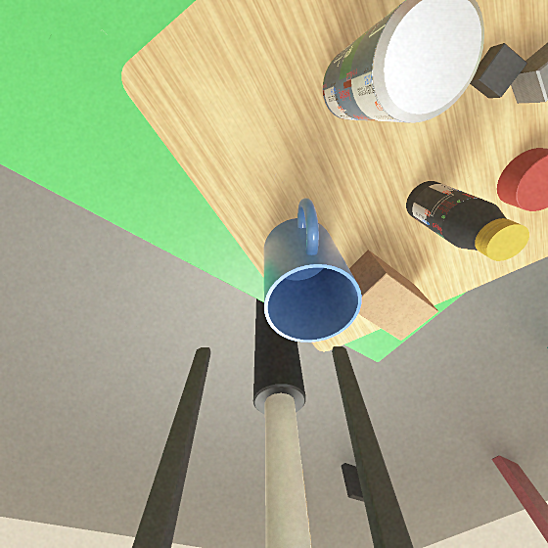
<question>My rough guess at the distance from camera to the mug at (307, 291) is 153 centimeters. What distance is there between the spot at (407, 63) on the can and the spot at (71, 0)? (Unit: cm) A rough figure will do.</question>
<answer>26 centimeters</answer>
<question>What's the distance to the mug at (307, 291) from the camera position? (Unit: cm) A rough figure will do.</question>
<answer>32 centimeters</answer>
